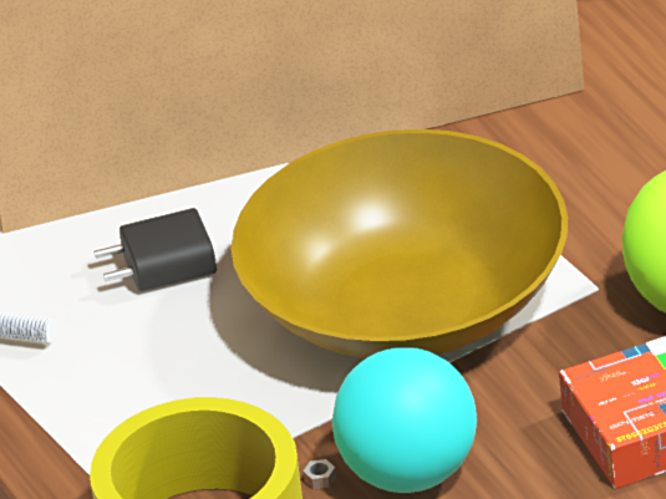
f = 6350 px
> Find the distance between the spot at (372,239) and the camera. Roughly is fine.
3.1 meters
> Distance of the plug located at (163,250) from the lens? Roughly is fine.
3.1 meters
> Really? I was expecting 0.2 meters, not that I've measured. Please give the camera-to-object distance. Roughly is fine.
3.1 meters
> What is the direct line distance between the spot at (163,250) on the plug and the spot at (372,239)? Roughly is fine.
0.1 meters
